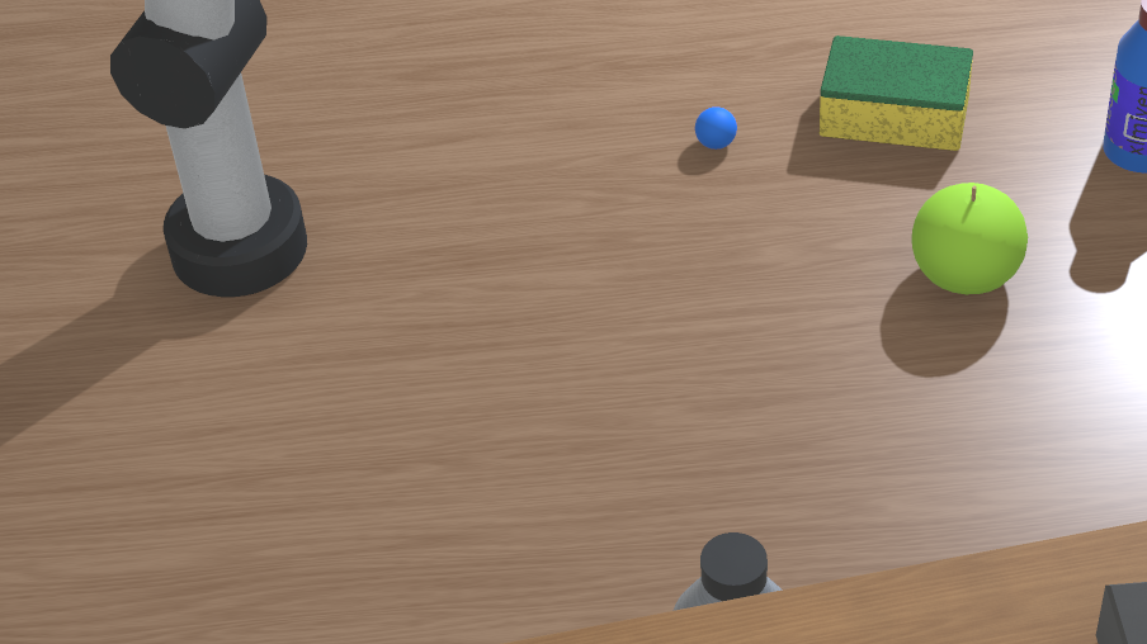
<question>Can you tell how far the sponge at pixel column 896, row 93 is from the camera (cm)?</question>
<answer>Approximately 133 cm</answer>
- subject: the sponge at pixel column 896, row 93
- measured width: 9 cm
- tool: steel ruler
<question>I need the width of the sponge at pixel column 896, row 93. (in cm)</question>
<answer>9 cm</answer>
